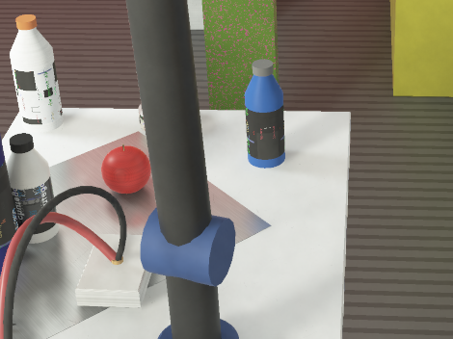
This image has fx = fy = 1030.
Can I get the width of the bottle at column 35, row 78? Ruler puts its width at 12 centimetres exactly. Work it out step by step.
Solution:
Physical span = 12.0 cm (as stated)
Answer: 12.0 cm
